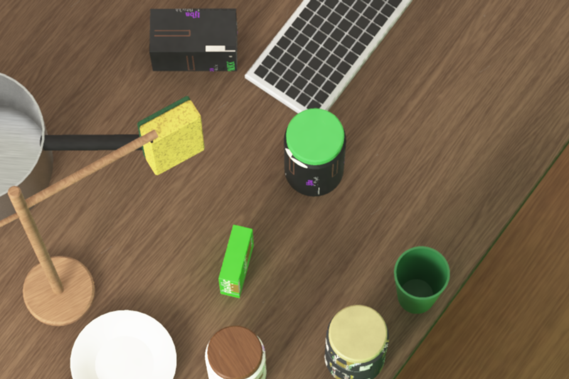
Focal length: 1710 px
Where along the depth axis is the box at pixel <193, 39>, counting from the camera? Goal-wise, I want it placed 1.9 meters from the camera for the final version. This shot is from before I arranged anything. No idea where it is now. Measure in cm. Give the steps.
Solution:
Actual span ≈ 12.6 cm
Endpoints: (149, 40), (236, 40)
Span in the image = 236 - 149 = 87 px
Distance from the camera = focal length × actual span / span in the image = 1710 × 12.6 / 87 = 247.7 cm
